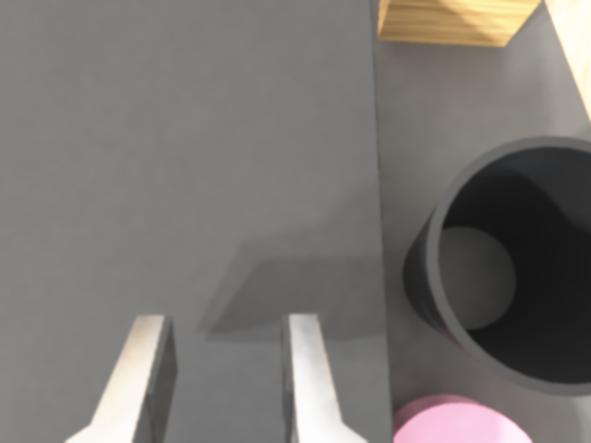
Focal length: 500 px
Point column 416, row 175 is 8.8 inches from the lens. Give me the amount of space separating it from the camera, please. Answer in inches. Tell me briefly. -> It's 8.8 inches away.
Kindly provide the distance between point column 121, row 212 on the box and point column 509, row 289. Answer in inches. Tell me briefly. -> It comes to 6.1 inches.
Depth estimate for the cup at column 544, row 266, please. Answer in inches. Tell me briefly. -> 7.6 inches.
